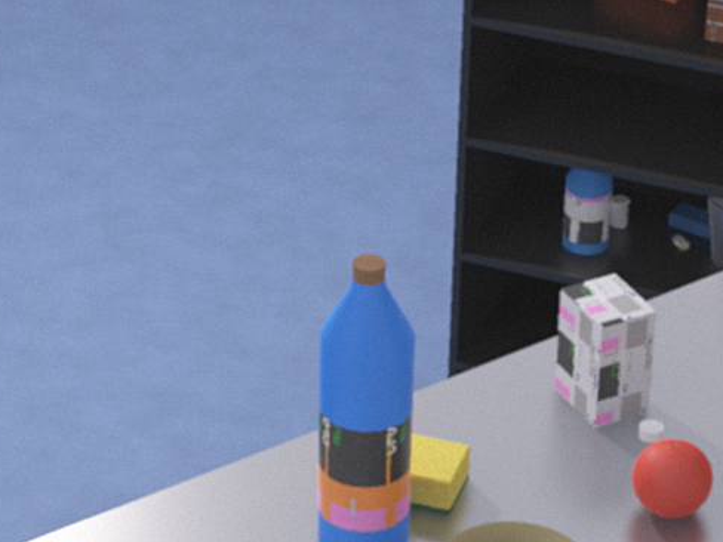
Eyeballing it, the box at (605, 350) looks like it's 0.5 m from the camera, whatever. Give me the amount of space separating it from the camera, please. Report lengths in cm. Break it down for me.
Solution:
Physical size ≈ 9.9 cm
Opposite edges: (557, 347), (652, 354)
Size in pixels = √((652 - 557)² + (354 - 347)²) = 95 px
Focal length ≈ 3110 px
Depth = focal length · physical size / size in pixels = 3110 · 9.9 / 95 = 324.1 cm
